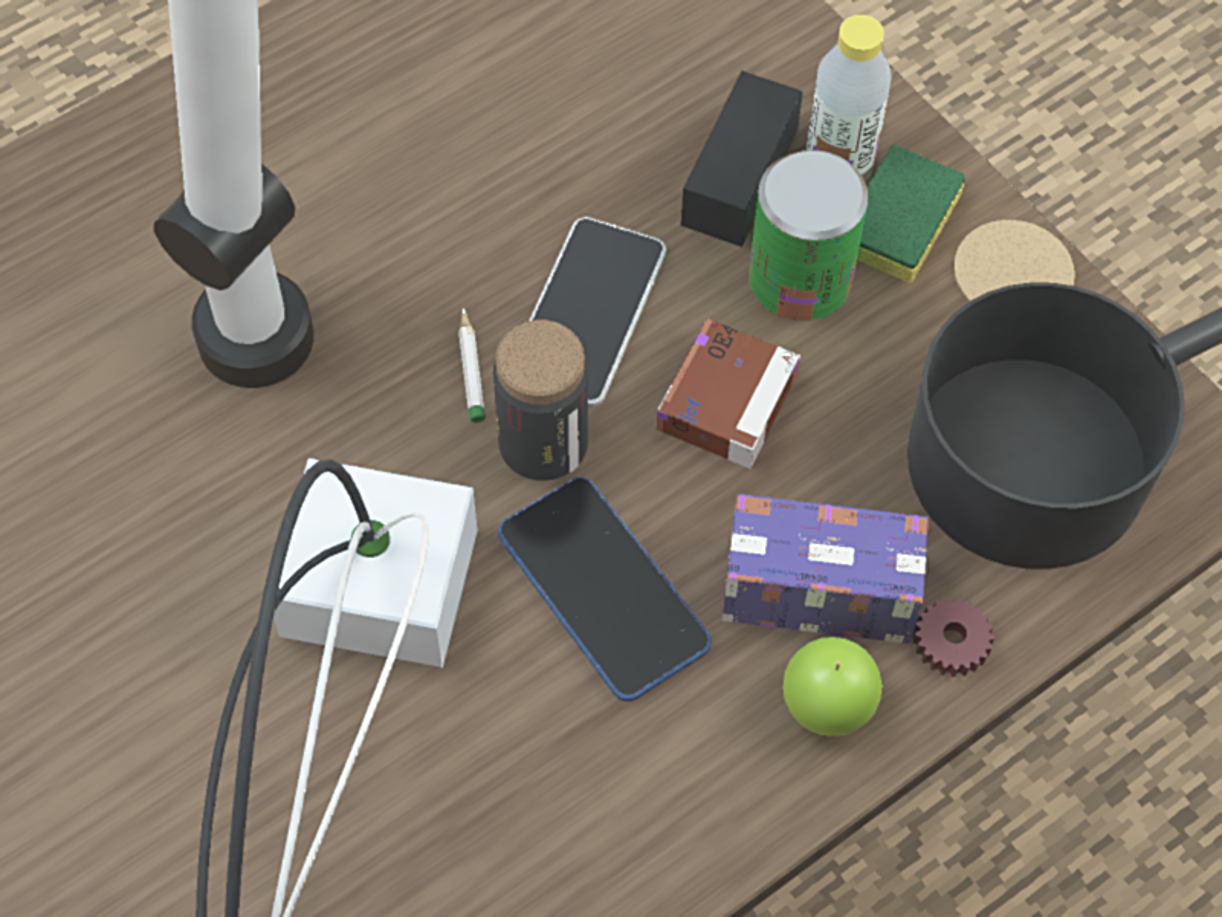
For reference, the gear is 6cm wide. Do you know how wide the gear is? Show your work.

Real size ≈ 6.0 cm (your figure)
Answer: 6.0 cm
